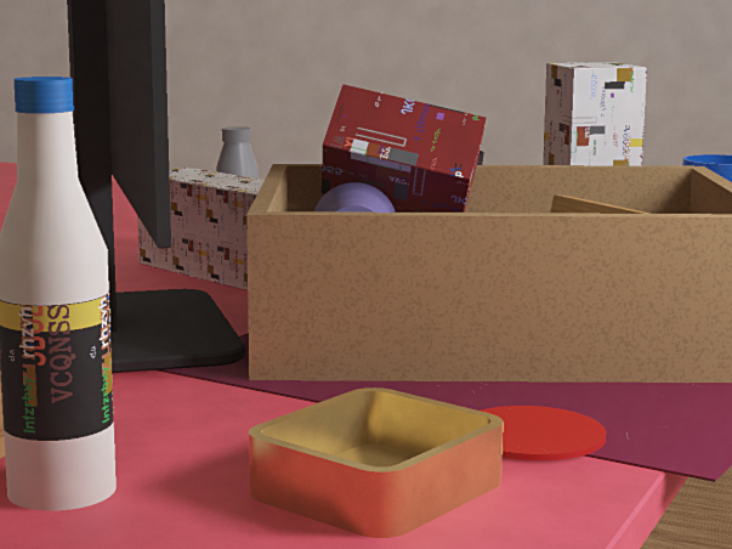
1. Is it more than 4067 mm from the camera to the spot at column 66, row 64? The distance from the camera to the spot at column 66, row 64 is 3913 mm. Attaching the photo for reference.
No
